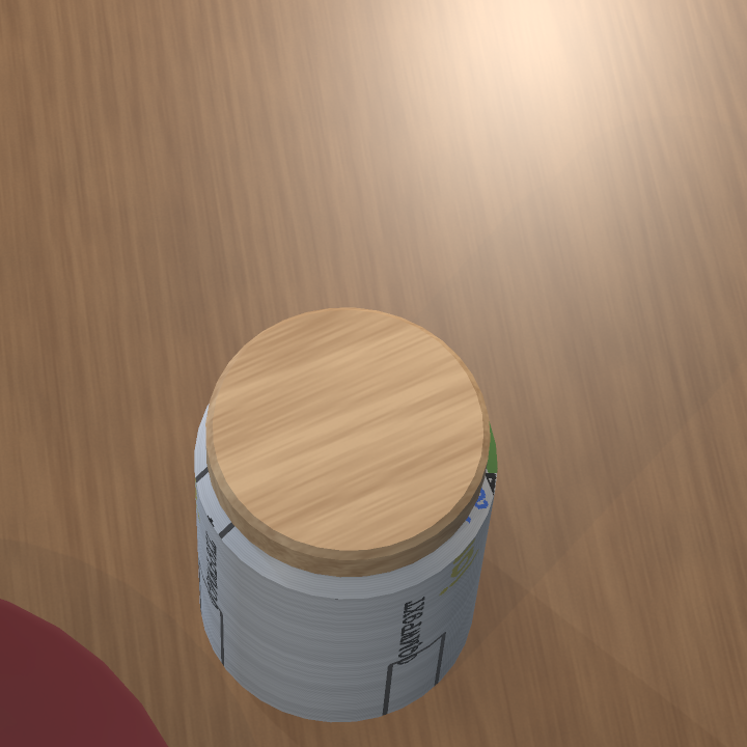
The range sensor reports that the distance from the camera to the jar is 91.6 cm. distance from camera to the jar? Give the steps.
Depth ≈ 91.6 cm (from the question)
Answer: 91.6 cm
